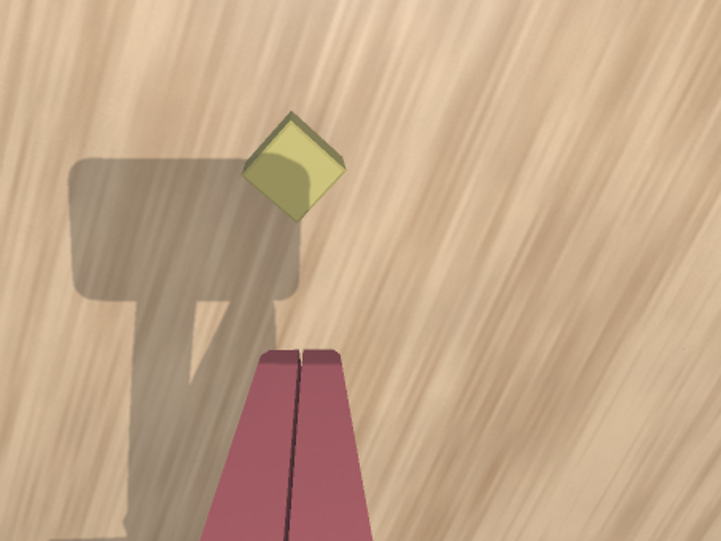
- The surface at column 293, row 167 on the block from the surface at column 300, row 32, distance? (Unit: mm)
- Roughly 45 millimeters
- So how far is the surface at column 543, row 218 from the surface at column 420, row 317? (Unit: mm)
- Roughly 56 millimeters
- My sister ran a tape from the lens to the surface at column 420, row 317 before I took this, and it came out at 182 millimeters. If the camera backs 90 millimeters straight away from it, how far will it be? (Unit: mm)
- 272 millimeters
